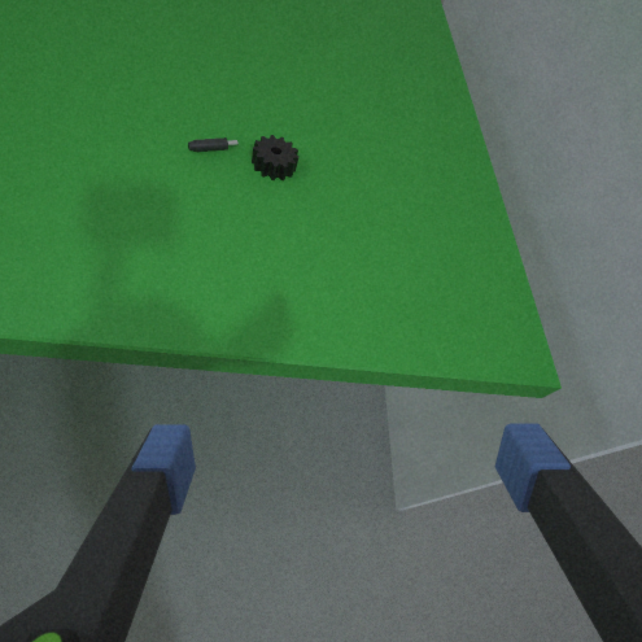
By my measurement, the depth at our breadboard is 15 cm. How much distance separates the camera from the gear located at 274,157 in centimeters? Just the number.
39.7

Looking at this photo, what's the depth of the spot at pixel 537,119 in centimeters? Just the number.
73

